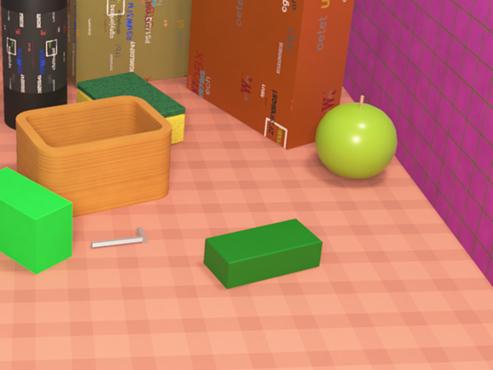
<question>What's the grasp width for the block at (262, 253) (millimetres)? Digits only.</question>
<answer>39</answer>
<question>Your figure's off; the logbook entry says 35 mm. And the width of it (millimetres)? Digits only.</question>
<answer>35</answer>
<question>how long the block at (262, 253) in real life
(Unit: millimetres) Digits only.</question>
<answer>76</answer>
